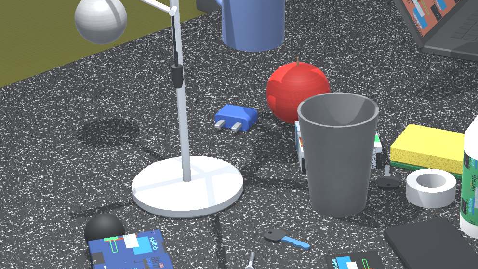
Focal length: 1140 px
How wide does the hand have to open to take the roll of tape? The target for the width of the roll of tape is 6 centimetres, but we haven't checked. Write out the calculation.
Distance from the camera ~ 120.3 cm
Opposite edges: (406, 188), (455, 188)
Span in the image = 455 - 406 = 49 px
Real span = distance from the camera * span in the image / focal length = 120.3 * 49 / 1140 = 5.2 cm
